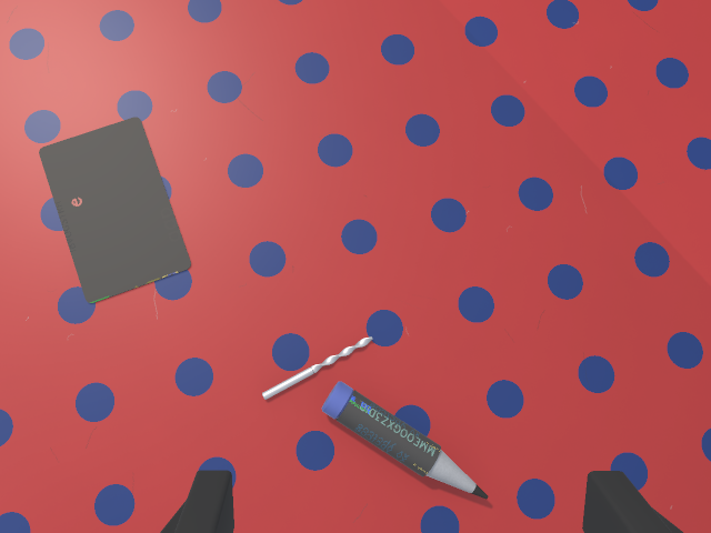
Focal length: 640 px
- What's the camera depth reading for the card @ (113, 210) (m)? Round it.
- Roughly 0.31 meters.
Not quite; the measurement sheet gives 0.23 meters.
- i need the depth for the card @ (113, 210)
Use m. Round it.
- 0.23 meters.
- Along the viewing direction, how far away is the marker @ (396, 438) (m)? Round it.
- Roughly 0.21 meters.
